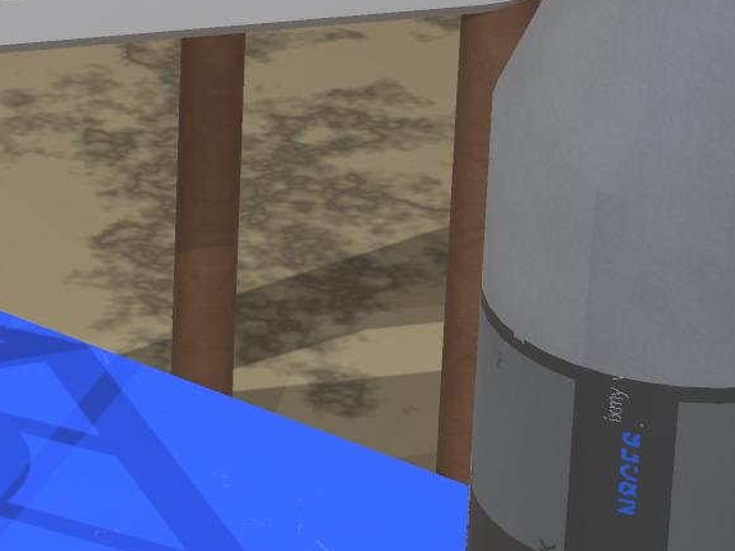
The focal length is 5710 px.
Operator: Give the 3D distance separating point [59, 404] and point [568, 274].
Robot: 12.6 inches
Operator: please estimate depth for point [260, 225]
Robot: 112.5 inches
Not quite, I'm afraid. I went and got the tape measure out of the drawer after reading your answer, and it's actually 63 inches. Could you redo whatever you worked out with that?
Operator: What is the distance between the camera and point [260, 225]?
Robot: 63 inches
